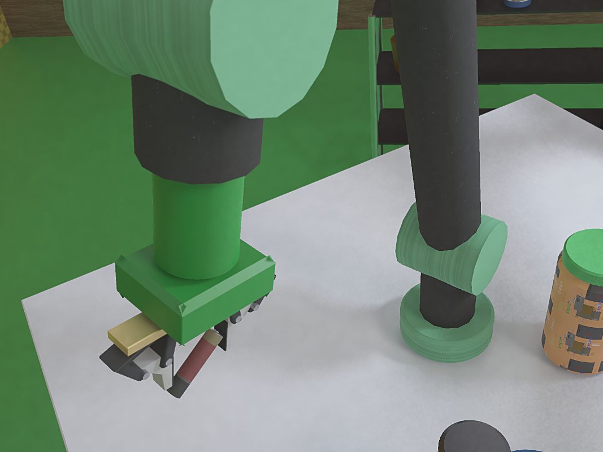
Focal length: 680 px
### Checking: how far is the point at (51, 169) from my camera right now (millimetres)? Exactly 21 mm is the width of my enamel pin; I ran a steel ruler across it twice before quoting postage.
about 2826 mm

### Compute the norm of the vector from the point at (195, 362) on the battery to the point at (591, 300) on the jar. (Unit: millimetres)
about 412 mm

